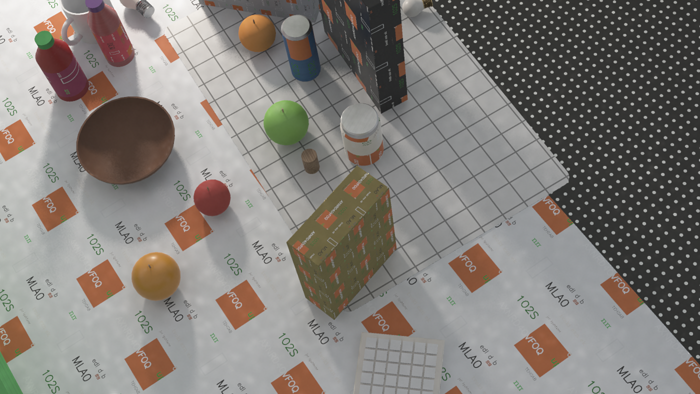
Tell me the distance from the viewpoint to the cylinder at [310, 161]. 1.78 m
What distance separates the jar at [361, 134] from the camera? 1.72 m
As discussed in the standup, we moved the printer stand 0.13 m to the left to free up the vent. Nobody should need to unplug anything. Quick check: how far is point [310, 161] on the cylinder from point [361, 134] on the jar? 0.11 m
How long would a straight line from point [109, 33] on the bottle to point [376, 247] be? 0.63 m
